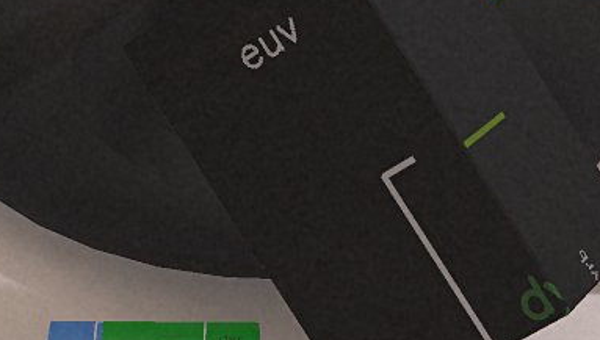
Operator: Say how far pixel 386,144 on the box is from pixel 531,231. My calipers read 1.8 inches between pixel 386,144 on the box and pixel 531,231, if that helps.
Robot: 1.8 inches
